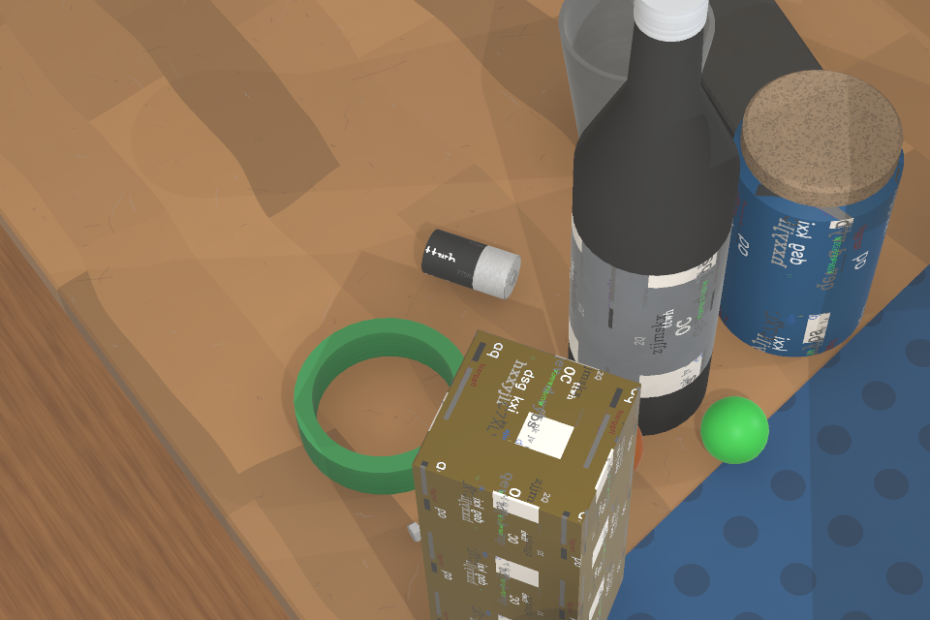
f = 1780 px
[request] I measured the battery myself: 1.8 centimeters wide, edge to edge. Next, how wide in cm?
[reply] Edge to edge, the battery spans 1.8 centimeters.
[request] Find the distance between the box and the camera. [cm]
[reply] Seen from the camera, the box lies at a depth of 52 centimeters.
